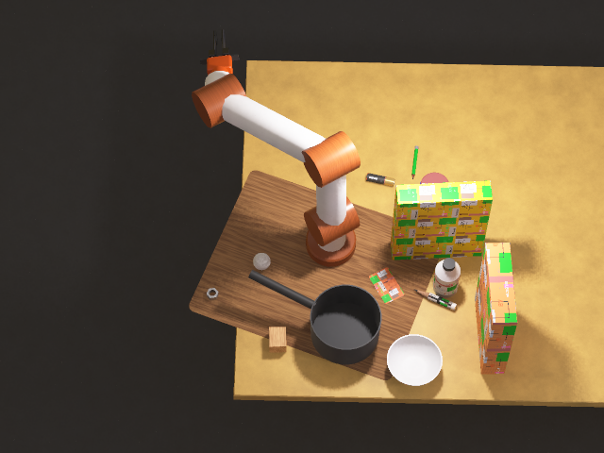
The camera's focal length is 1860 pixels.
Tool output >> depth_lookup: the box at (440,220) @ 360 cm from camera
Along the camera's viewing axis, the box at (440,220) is 360 cm out.
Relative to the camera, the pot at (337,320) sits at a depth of 368 cm.
